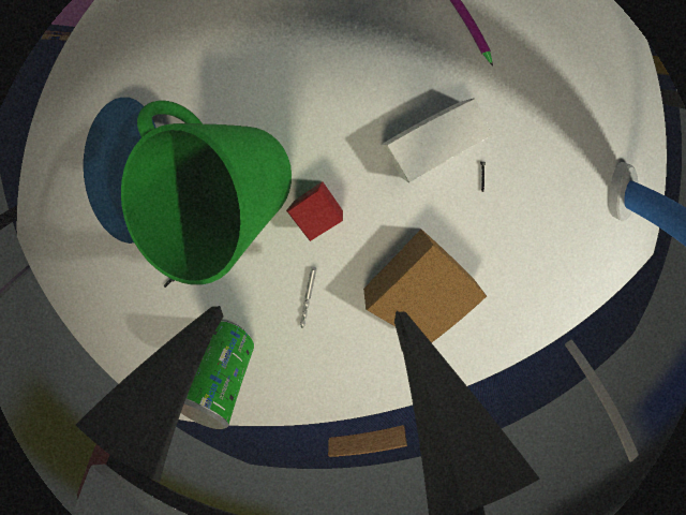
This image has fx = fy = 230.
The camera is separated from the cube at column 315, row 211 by 164 millimetres.
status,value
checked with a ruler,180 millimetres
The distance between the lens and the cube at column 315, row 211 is 180 millimetres.
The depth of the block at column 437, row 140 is 155 millimetres.
